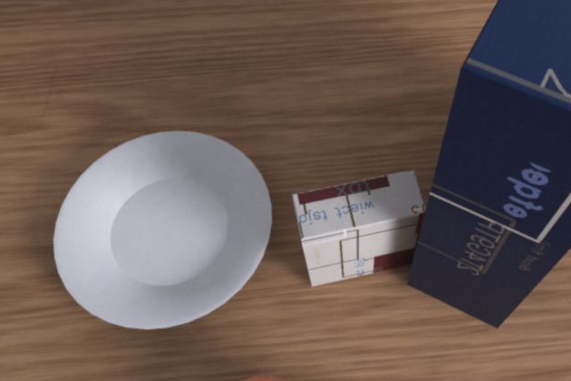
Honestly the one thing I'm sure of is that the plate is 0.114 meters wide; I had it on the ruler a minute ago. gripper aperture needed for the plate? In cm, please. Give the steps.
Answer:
Actual span ≈ 11.4 cm (from the question)
Answer: 11.4 cm
